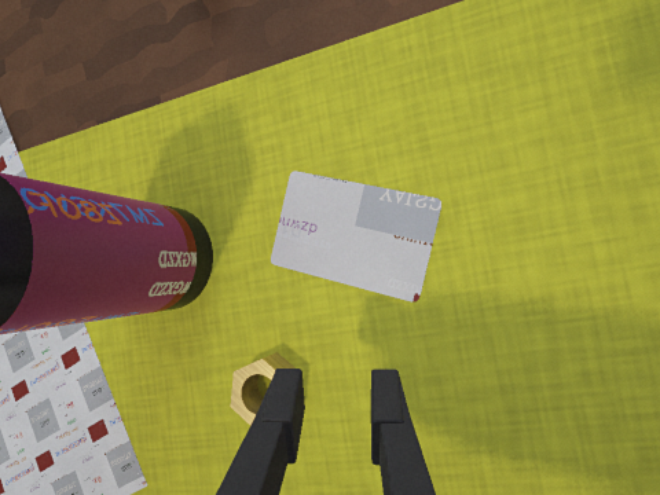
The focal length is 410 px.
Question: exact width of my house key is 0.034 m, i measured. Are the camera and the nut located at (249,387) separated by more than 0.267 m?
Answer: Nope.

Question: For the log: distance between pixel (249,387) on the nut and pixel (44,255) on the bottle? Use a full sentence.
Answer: Measured point to point, pixel (249,387) on the nut and pixel (44,255) on the bottle are 0.118 m apart.

